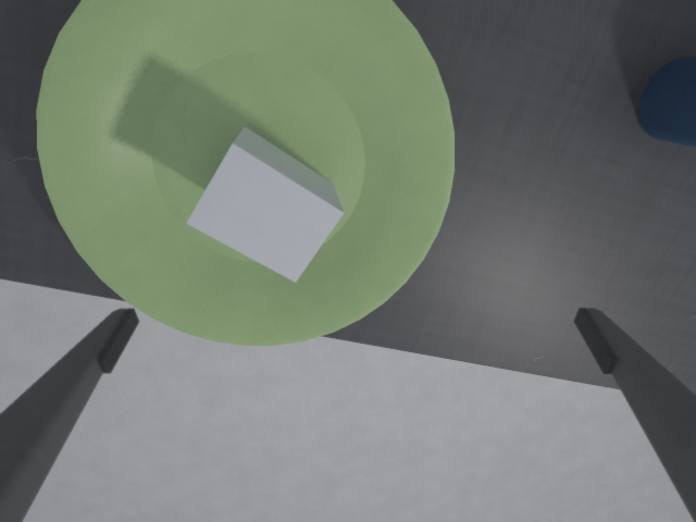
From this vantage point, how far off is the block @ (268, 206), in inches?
6.6
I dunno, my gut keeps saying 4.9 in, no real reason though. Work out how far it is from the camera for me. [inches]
6.6
